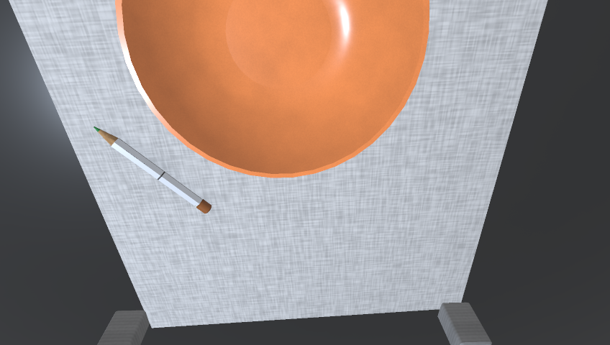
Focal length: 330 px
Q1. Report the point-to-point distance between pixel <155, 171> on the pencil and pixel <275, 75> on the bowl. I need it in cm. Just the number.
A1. 11.7

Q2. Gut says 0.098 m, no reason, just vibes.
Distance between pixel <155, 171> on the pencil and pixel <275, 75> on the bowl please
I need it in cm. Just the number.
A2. 11.7

